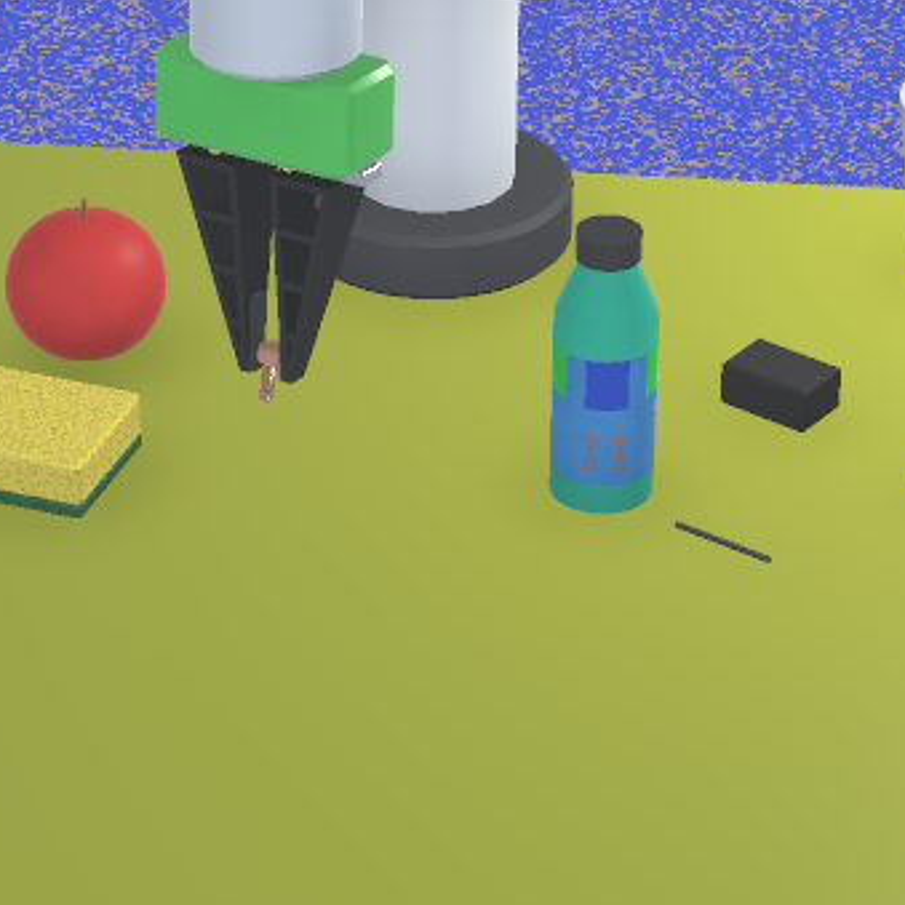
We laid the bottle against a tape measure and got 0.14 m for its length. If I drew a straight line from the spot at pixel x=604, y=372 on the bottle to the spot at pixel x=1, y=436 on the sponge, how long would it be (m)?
0.27 m

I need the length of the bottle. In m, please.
0.14 m

